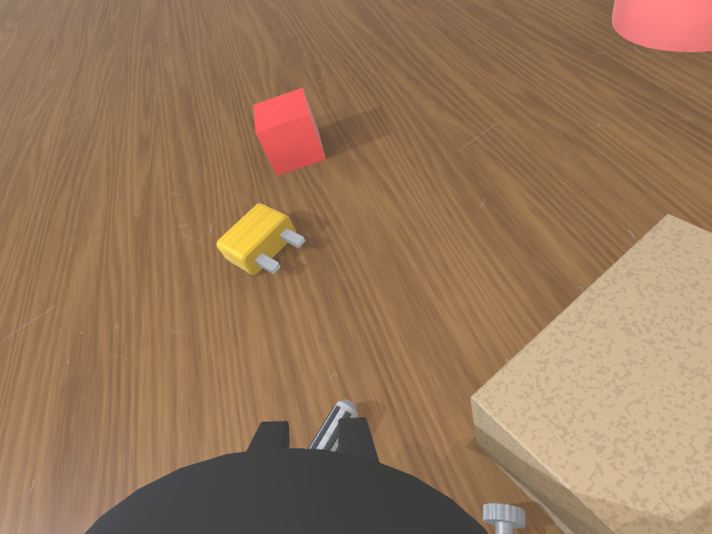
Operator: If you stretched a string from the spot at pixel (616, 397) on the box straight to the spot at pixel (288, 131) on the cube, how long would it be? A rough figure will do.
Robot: About 0.25 metres.
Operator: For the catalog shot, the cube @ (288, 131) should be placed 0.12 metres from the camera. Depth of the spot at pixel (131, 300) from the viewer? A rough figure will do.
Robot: About 0.29 metres.
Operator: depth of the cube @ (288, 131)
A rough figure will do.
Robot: About 0.31 metres.
